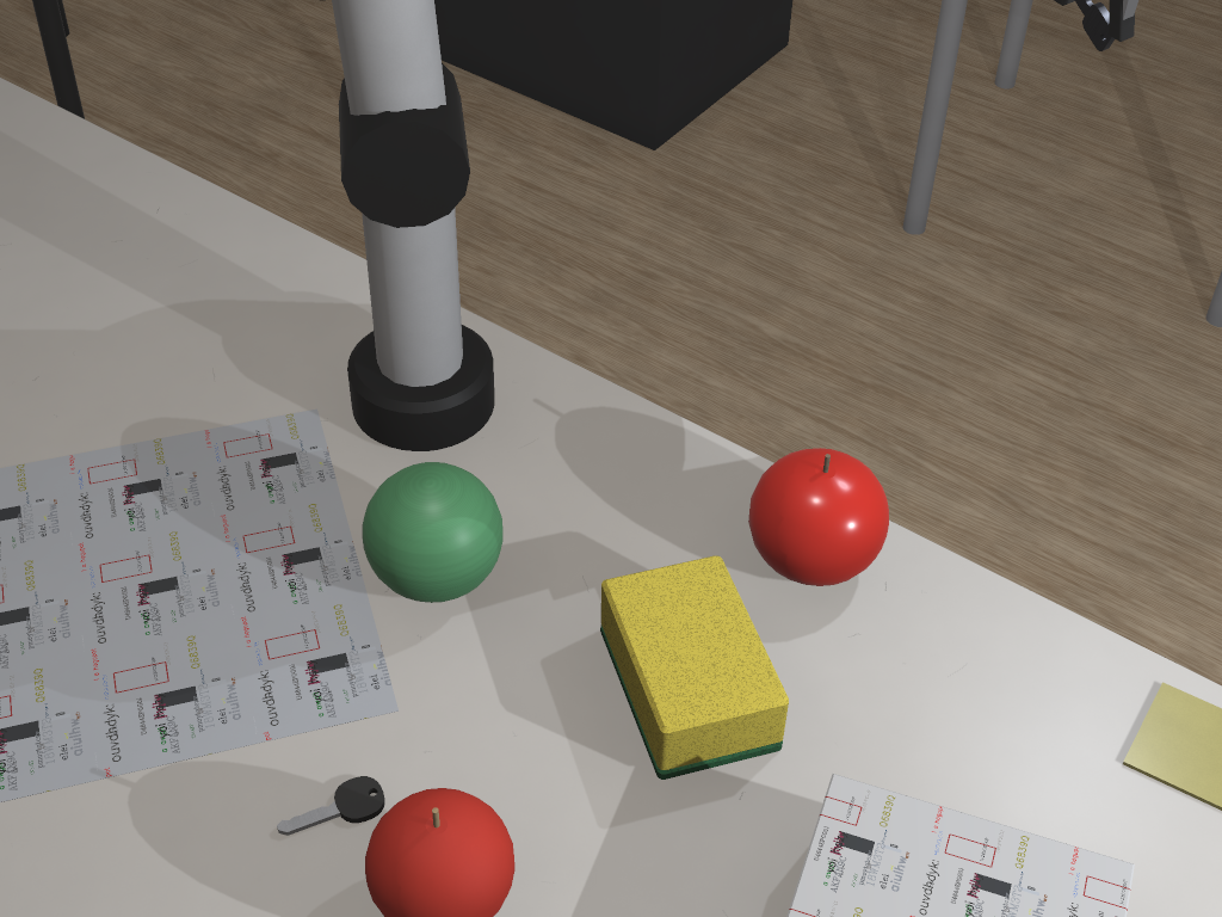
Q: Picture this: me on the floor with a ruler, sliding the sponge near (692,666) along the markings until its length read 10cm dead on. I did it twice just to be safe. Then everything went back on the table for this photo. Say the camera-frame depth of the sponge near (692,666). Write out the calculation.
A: True size ≈ 10.0 cm, as given
Edges: (656, 568), (732, 762)
Size in the image = √((732 − 656)² + (762 − 568)²) = 208 px
Focal length ≈ 1700 px
Depth = focal length × true size ÷ size in the image = 1700 × 10.0 ÷ 208 = 81.7 cm
